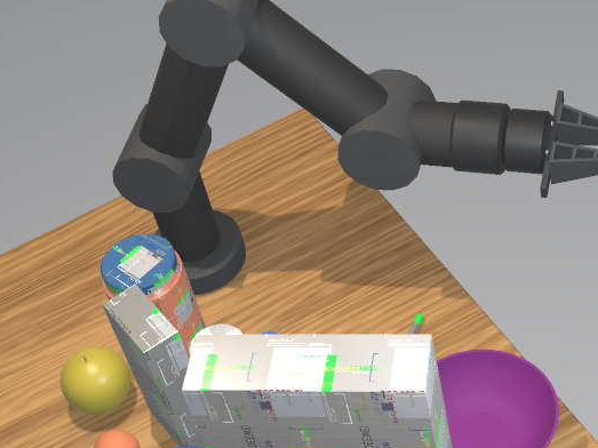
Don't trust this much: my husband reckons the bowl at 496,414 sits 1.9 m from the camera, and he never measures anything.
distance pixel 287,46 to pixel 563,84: 1.82 m.
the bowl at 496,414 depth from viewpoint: 1.39 m.
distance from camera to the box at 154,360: 1.31 m.
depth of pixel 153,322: 1.32 m.
